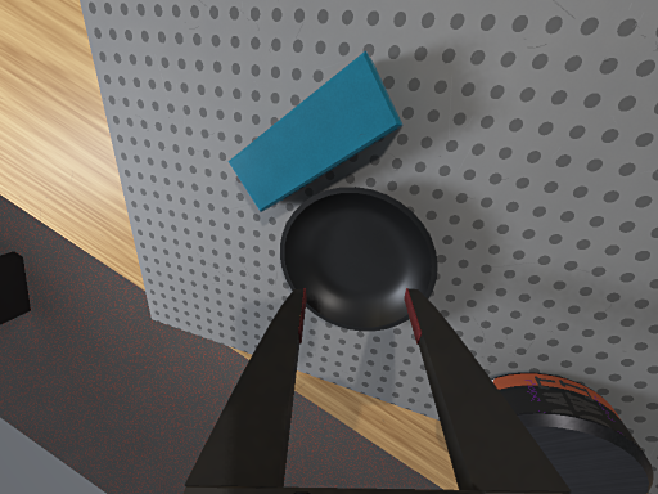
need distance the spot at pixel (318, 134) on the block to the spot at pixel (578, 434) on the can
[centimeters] 19.7
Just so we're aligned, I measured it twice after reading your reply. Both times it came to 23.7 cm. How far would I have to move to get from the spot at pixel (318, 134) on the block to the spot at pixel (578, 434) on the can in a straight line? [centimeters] 23.7
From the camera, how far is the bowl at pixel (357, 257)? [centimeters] 20
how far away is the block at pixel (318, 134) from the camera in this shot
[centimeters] 15.2
